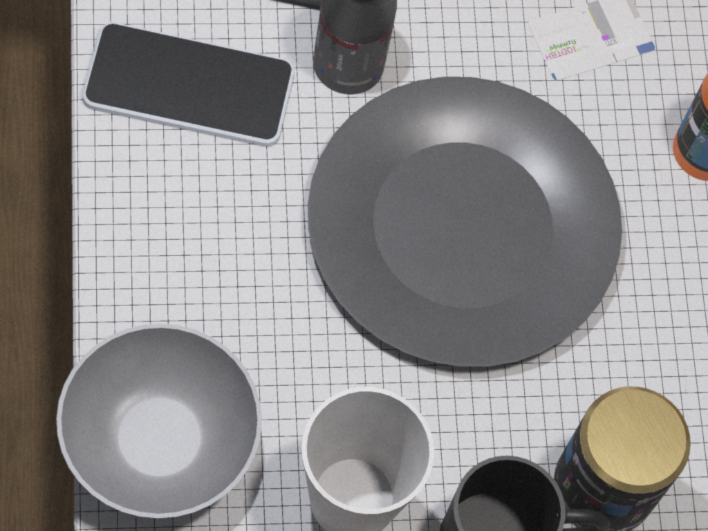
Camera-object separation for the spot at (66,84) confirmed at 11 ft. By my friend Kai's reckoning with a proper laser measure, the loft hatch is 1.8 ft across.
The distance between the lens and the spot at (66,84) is 11 ft.
